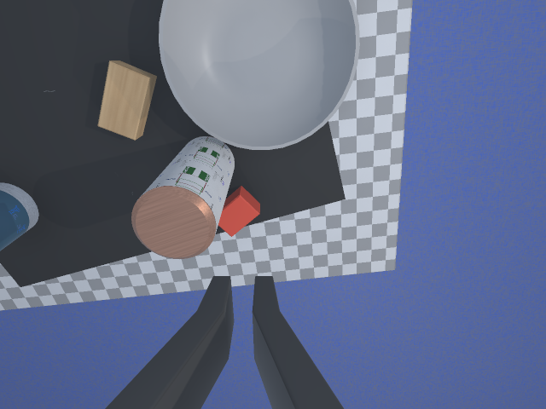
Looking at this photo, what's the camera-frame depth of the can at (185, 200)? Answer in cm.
19
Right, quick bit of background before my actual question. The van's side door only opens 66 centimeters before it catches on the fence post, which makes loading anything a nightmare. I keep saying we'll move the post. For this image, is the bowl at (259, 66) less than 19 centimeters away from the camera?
No.
